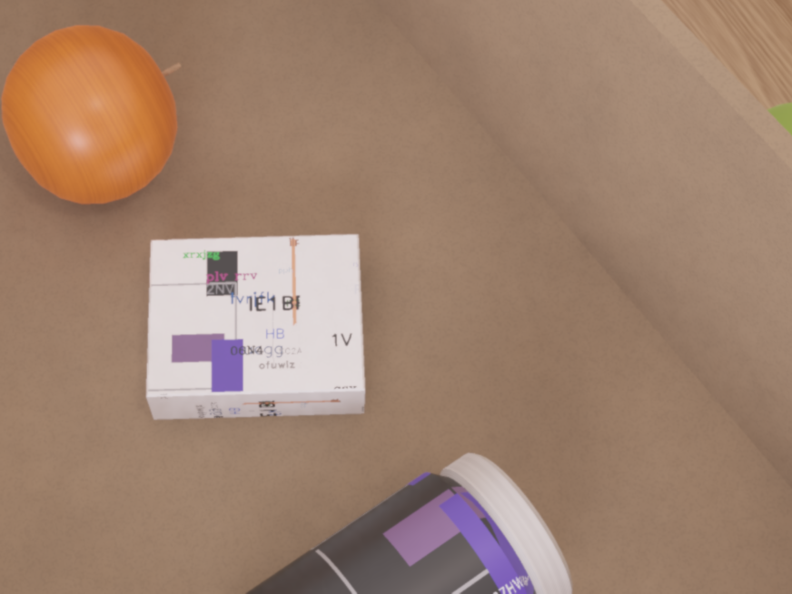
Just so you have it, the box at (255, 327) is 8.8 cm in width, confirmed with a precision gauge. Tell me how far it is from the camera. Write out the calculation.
True span = 8.8 cm, as given
Edge pixels: (148, 329), (361, 323)
Span in pixels = sqrt((361 - 148)**2 + (329 - 323)**2) = 213 px
Focal length ~ 1460 px
Depth = focal length * true span / span in pixels = 1460 * 8.8 / 213 = 60.3 cm
